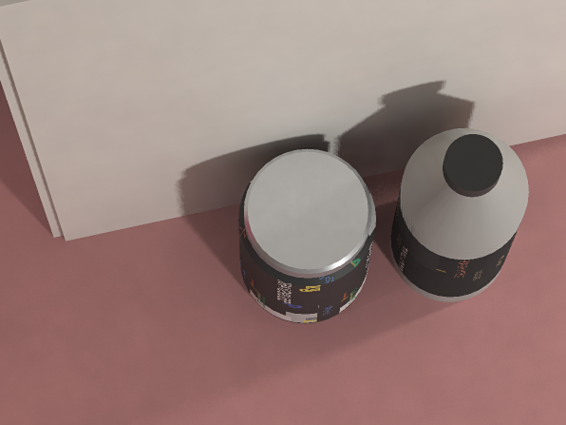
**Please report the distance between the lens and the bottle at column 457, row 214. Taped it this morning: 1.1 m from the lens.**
You said it's 1.1 m.

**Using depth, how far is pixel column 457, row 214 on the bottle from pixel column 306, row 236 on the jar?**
It comes to 0.06 m.

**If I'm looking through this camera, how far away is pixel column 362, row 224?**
The depth is 1.12 m.

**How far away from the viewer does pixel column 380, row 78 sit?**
That's 1.07 m.

